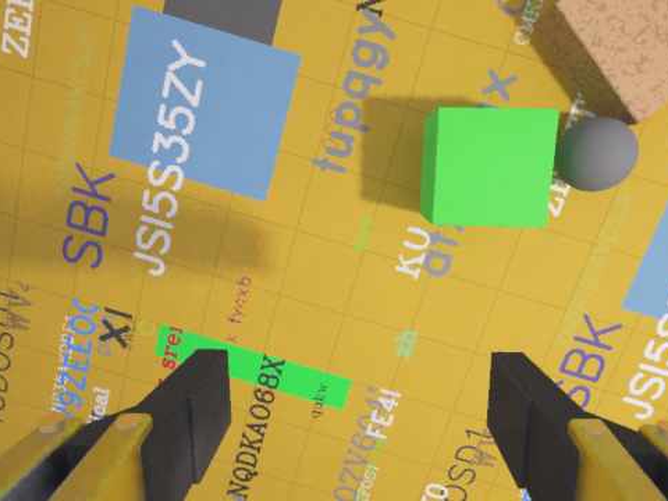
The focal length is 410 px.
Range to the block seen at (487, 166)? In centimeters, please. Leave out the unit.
19
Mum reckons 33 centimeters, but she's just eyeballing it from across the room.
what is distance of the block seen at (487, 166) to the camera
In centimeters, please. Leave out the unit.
19
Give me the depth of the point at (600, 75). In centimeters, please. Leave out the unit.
20.2
